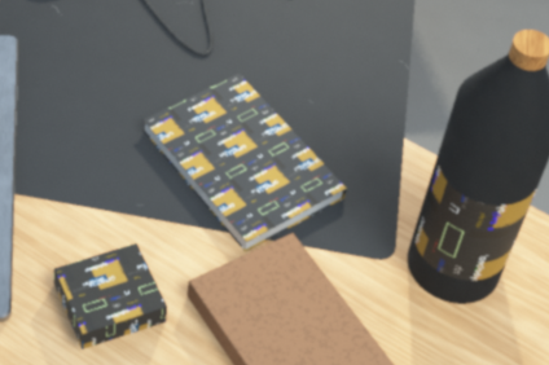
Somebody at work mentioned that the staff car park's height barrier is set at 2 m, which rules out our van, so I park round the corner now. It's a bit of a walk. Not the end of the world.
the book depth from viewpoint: 1.4 m
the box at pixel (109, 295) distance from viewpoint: 1.3 m
